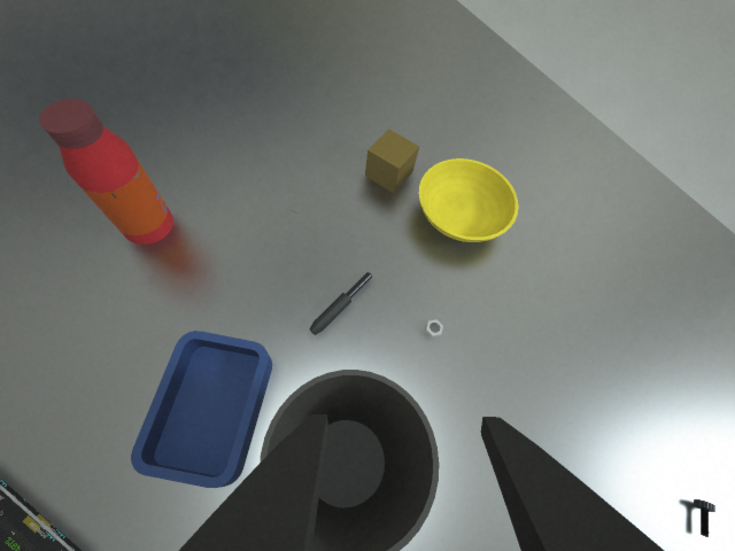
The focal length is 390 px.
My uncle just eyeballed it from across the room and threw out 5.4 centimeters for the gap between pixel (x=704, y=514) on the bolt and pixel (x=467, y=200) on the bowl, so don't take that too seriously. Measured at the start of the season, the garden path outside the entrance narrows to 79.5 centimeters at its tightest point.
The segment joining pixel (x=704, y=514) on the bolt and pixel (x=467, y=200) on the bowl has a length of 29.9 centimeters.
